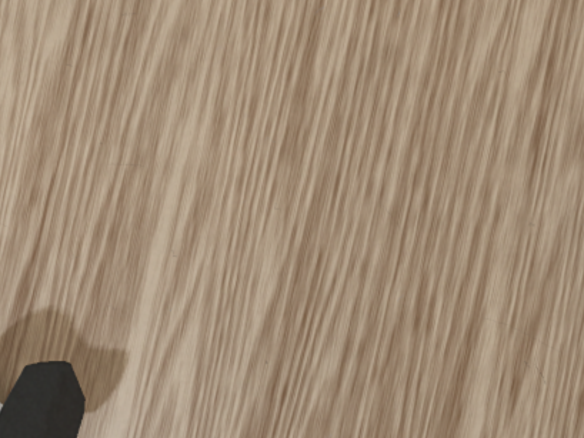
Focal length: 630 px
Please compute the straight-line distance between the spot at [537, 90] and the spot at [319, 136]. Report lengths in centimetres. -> Roughly 6.2 centimetres
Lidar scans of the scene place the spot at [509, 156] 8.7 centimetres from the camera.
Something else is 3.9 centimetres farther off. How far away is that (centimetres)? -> 12.6 centimetres
